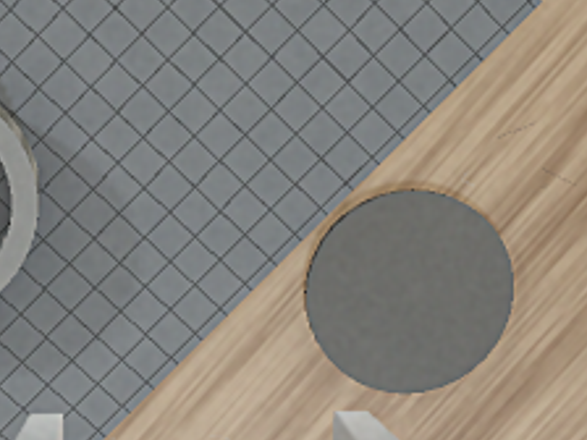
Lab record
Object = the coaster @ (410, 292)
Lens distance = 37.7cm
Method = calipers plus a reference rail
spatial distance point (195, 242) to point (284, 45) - 7.5cm.
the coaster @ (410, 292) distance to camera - 37.7cm.
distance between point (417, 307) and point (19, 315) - 14.1cm.
